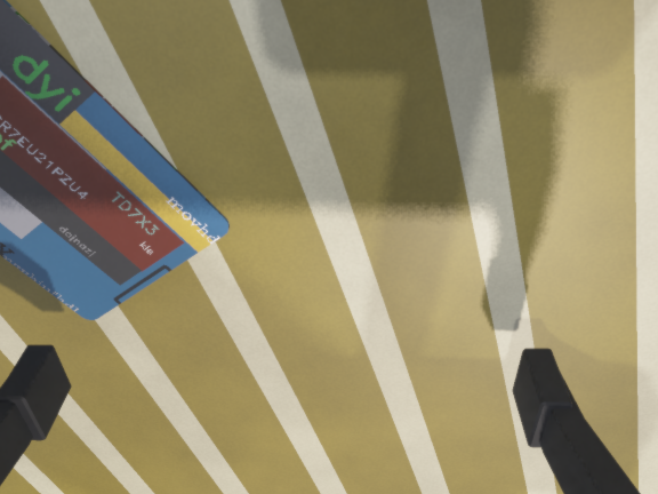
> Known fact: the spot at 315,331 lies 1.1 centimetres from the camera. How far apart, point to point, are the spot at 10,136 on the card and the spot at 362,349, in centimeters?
9.8 centimetres.
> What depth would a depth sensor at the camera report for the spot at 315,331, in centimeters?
I think there's been a mix-up: it looks like 15 centimetres, not 1.1 centimetres.
